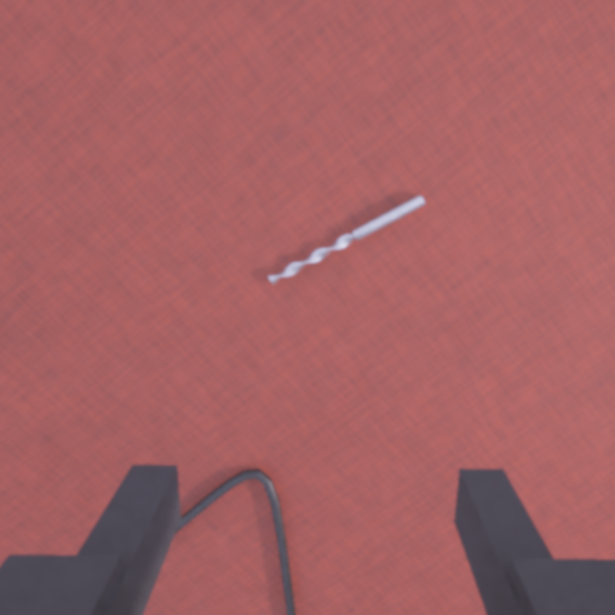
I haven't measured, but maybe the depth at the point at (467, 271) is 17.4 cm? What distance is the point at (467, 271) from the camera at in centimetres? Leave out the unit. 19.5
